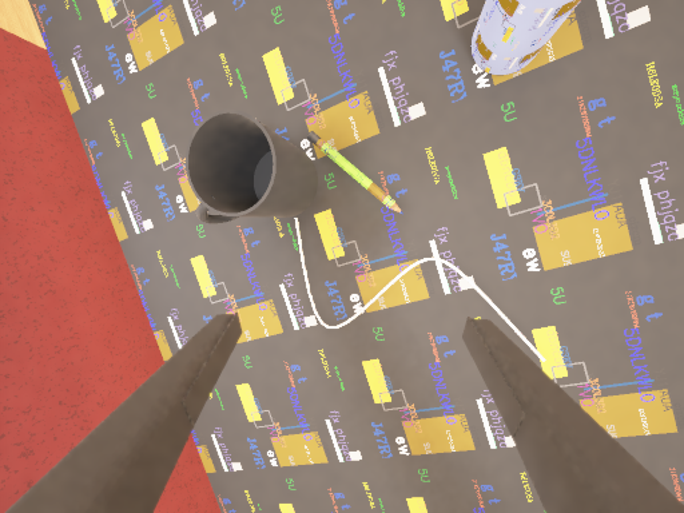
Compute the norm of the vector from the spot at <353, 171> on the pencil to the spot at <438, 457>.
~38.5 centimeters.
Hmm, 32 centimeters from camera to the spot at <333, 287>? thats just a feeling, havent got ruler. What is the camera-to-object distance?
~34.5 centimeters.
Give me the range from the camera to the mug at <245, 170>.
~32.3 centimeters.
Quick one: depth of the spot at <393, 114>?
~29.9 centimeters.
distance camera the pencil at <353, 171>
~30.8 centimeters.
